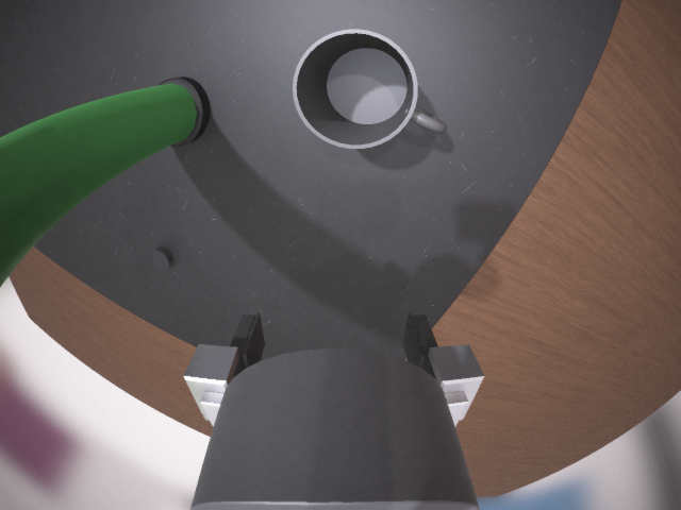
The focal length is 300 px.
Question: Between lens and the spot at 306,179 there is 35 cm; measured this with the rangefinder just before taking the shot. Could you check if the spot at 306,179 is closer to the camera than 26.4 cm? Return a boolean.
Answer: False

